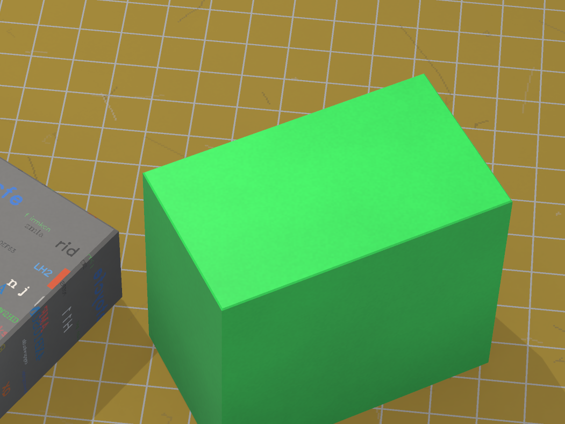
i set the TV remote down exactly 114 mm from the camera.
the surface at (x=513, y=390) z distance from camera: 565 mm
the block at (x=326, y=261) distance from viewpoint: 511 mm
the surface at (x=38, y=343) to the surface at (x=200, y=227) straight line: 60 mm
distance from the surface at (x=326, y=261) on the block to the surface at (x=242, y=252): 18 mm
